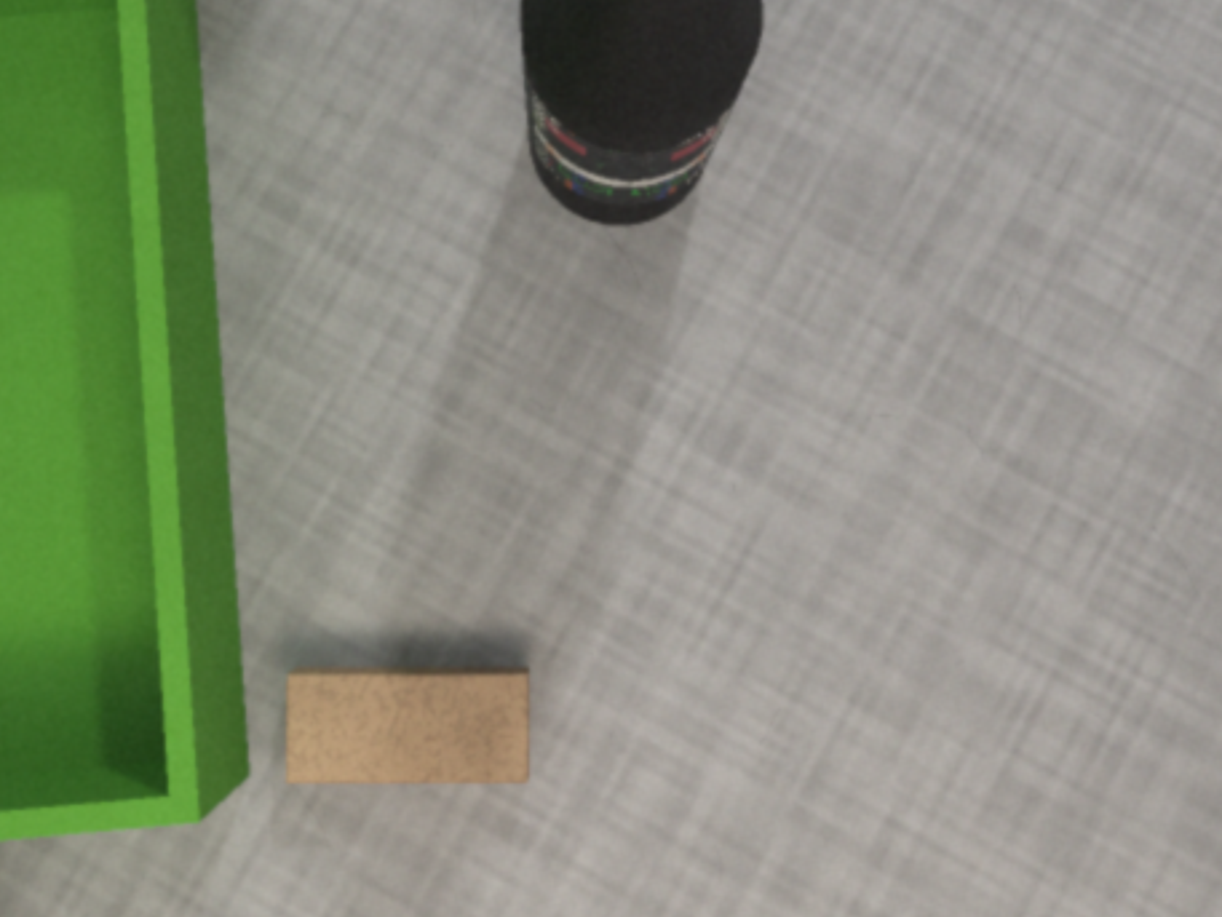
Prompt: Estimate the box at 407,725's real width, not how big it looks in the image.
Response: 0.035 m

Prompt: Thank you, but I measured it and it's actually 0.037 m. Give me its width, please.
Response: 0.037 m

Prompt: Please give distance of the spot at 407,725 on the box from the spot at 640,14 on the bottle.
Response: 0.265 m

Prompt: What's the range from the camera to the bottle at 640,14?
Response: 0.376 m

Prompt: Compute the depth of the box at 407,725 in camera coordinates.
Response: 0.536 m

